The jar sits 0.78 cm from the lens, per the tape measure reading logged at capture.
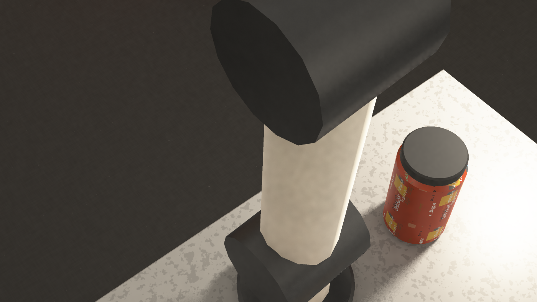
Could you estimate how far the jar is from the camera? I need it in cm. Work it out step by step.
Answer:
0.78 cm can't be right, so I'll go by the picture.
Real size: about 7.7 cm
Endpoints: (391, 176), (458, 193)
Size in pixels = sqrt((458 - 391)^2 + (193 - 176)^2) = 69 px
Focal length: about 680 px
Distance from the camera = focal length * real size / size in pixels = 680 * 7.7 / 69 = 75.9 cm
